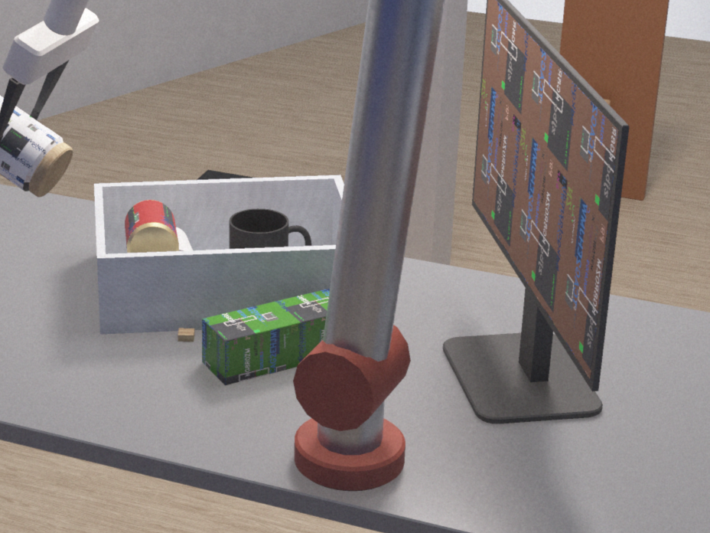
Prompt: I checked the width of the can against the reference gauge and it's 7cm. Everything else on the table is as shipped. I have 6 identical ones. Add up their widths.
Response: 42cm

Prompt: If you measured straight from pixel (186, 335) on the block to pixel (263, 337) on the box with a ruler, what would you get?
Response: approximately 14cm

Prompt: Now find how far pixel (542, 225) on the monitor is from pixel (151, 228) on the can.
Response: approximately 53cm

